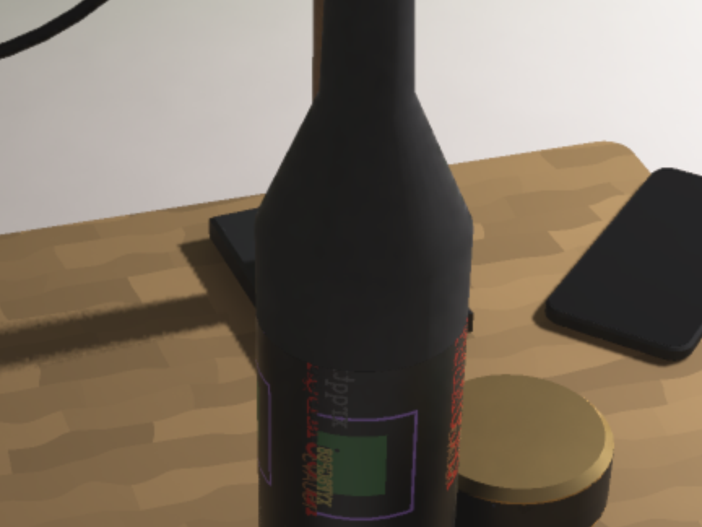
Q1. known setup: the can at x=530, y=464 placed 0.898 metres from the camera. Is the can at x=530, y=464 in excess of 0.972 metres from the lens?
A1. no

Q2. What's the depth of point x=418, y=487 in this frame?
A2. 0.785 metres

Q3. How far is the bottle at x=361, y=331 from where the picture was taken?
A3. 0.732 metres

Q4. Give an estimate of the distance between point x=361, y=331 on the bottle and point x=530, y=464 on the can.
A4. 0.196 metres

